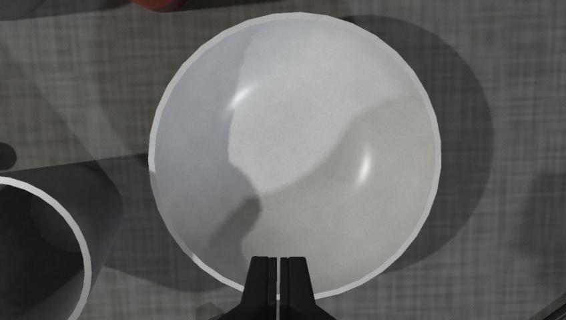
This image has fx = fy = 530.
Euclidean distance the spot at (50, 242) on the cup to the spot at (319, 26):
0.202 meters
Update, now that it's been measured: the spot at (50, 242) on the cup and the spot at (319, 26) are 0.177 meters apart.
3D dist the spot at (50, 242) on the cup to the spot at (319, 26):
0.177 meters
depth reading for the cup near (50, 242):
0.279 meters
